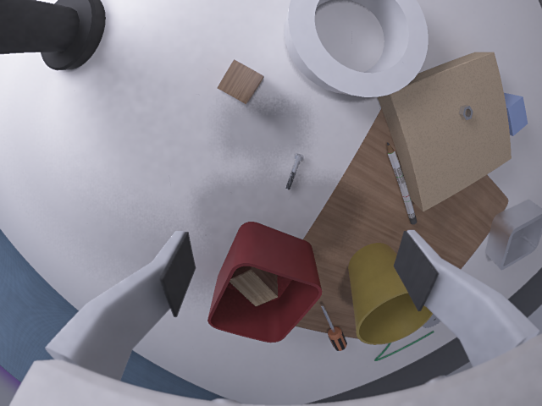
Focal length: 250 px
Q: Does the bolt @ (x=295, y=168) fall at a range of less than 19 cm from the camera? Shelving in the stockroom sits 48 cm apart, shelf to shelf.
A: nope
